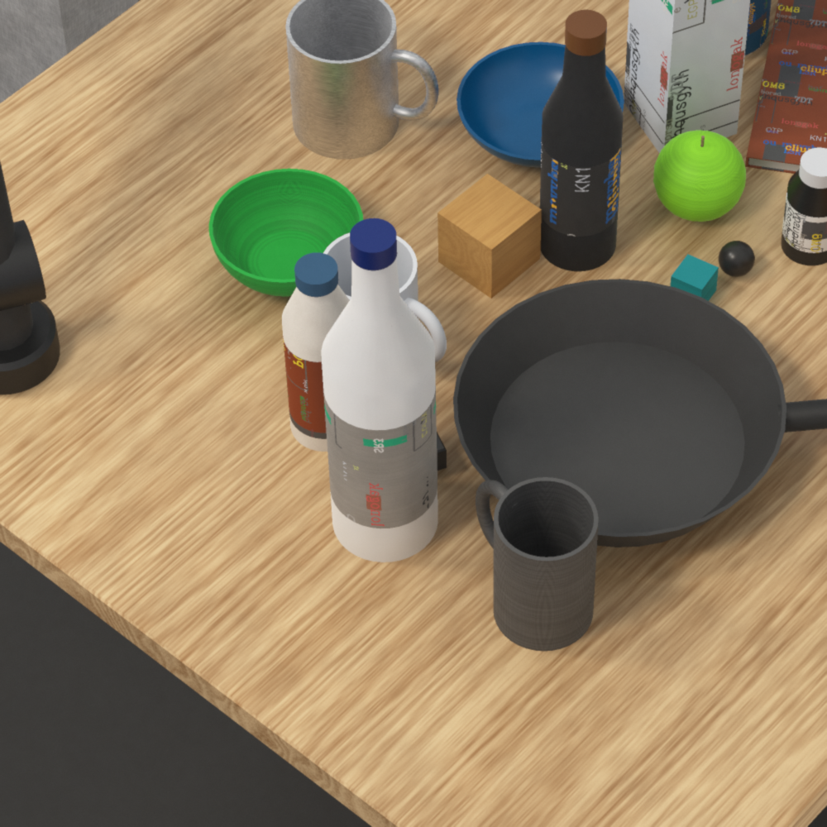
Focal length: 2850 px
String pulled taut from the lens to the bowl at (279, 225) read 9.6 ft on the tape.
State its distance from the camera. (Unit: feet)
9.6 ft.
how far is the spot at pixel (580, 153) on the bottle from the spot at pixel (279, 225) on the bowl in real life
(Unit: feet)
Approx. 1.1 ft.
